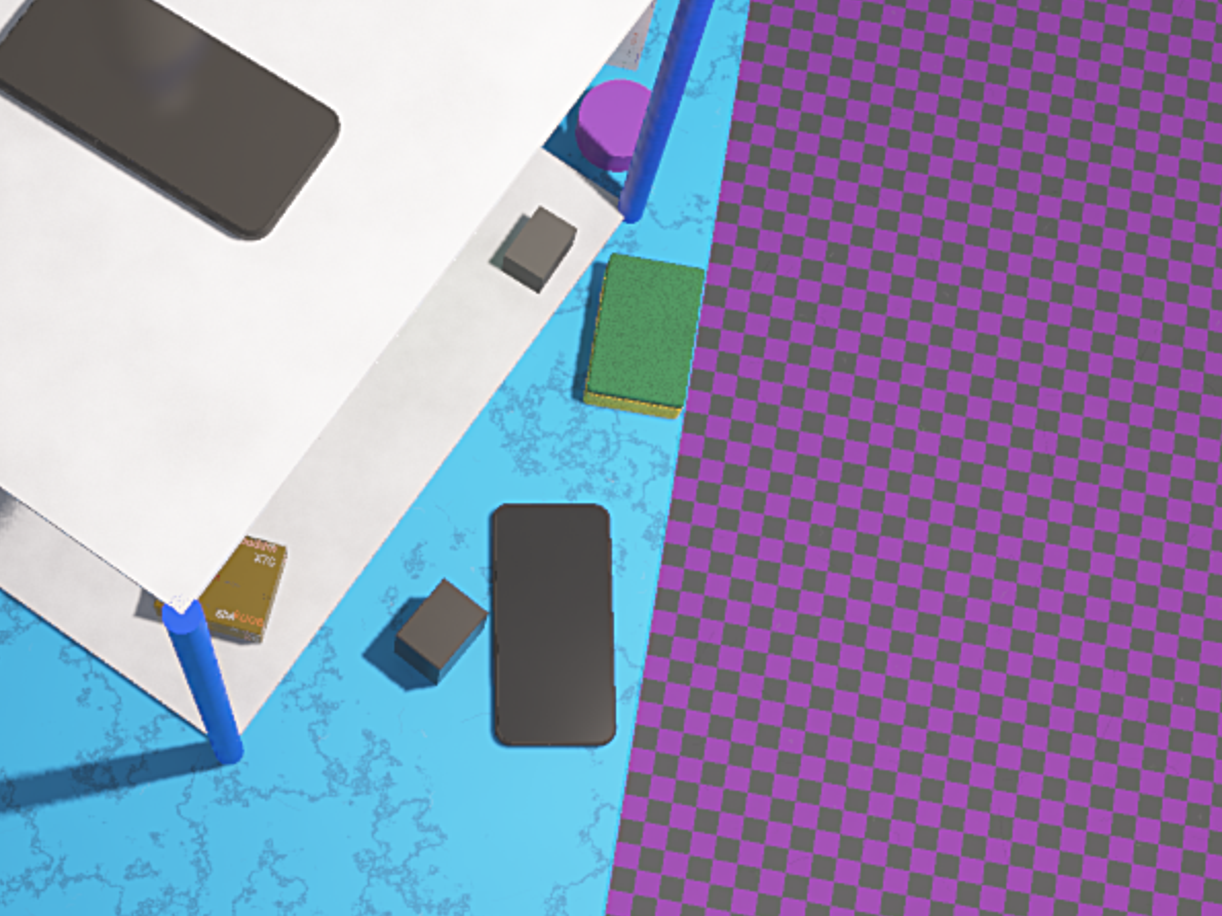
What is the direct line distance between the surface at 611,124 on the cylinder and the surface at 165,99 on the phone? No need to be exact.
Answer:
42 centimeters.
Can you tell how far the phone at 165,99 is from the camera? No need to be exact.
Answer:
84 centimeters.
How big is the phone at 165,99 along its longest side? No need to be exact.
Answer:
15 centimeters.
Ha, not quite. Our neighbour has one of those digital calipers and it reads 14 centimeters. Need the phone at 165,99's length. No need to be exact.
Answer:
14 centimeters.
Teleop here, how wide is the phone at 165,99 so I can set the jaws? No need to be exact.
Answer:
7 centimeters.
